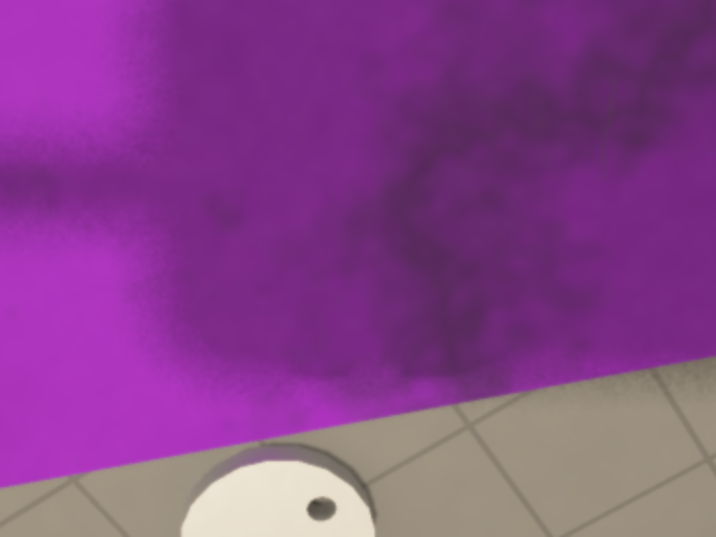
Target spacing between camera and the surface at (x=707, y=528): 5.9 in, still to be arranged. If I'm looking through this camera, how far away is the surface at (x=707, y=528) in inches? ~6.6 in.
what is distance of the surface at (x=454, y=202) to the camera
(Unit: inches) ~5.6 in.
